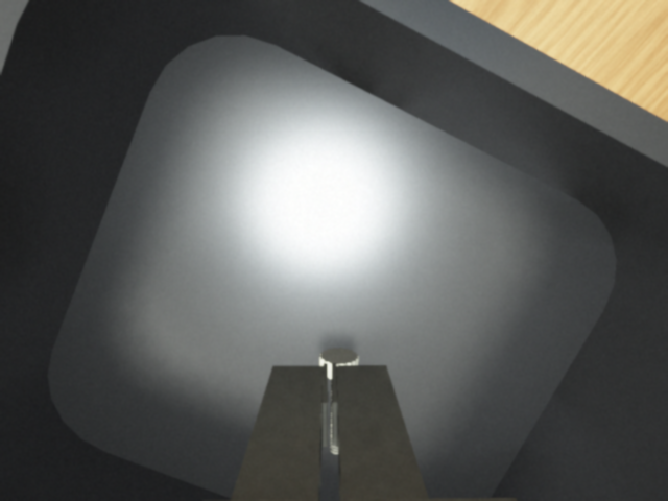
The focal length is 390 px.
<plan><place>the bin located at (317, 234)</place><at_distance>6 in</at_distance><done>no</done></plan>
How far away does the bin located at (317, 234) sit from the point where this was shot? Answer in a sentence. The z-distance from the camera to the bin located at (317, 234) is 5.7 in.
